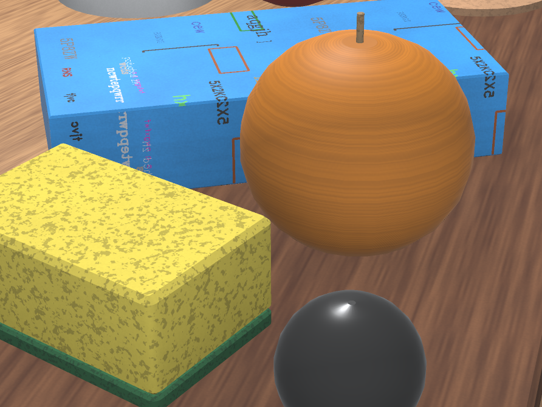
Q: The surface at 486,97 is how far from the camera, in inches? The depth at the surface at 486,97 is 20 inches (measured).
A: 20 inches, going by the figure you gave.
